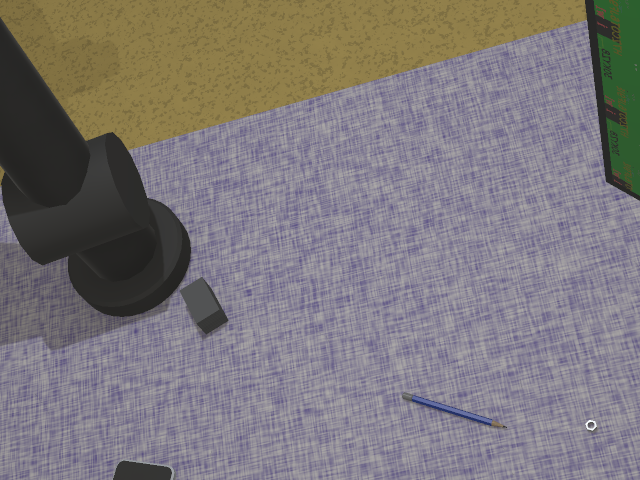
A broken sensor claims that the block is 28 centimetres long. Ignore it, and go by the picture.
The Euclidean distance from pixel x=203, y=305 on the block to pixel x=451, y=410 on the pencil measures 30 centimetres.
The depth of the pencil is 112.2 centimetres.
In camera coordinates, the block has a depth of 123.5 centimetres.
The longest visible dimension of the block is 5.6 centimetres.
